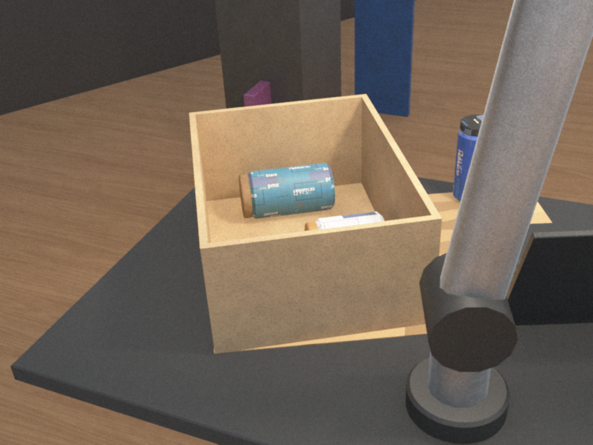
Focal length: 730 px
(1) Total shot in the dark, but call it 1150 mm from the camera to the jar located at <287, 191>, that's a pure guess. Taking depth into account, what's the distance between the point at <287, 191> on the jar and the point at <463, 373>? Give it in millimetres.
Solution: The distance is about 488 mm.
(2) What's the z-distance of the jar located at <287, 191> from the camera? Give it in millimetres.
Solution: About 1185 mm.
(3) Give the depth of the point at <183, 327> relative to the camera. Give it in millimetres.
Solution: 1012 mm, roughly.
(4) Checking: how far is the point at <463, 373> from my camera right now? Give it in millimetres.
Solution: 793 mm.
